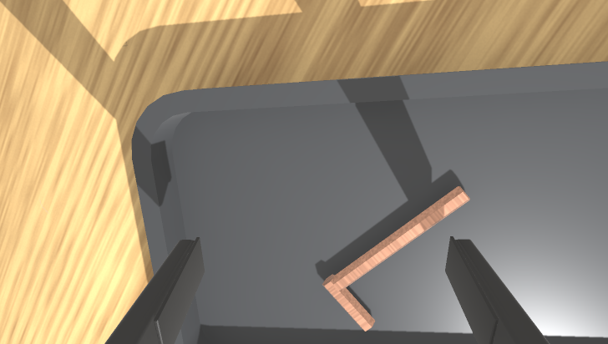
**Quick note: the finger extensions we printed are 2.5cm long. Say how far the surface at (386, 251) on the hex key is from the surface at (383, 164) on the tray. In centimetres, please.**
about 3.2 cm

